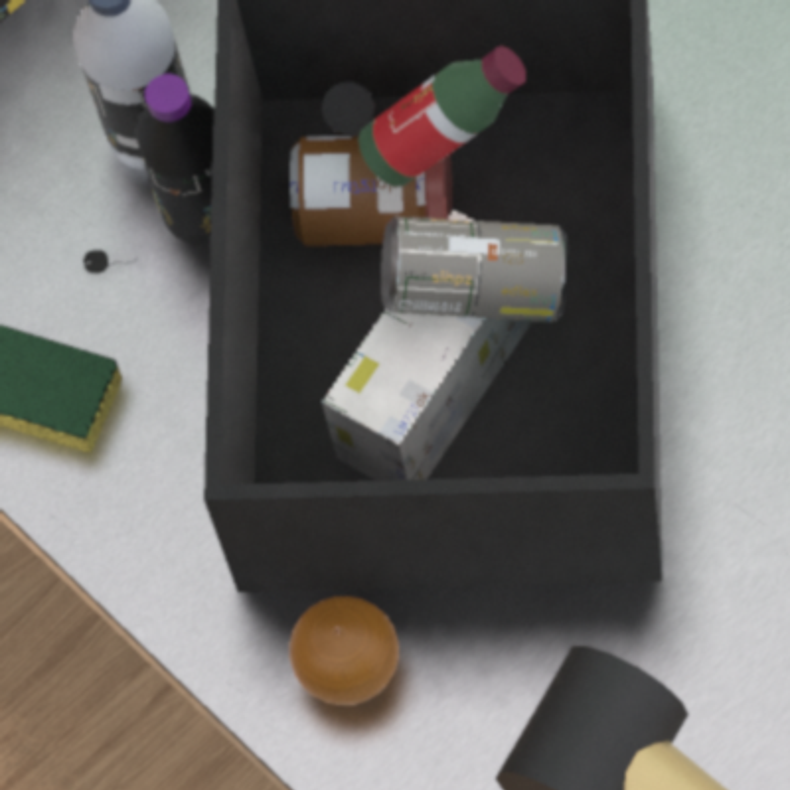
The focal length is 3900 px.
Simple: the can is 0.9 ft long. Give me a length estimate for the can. I'll go with the given 0.9 ft.
